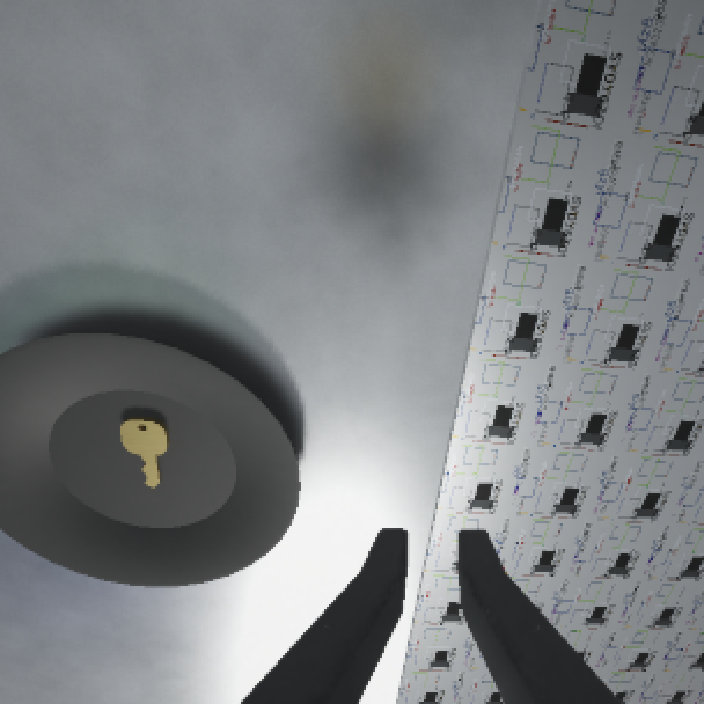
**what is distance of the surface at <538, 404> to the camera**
38.9 inches

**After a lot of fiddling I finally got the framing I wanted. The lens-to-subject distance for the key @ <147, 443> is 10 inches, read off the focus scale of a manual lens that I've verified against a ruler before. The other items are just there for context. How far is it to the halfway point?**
5 inches

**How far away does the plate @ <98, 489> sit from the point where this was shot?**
10.7 inches

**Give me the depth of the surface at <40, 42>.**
7.5 inches

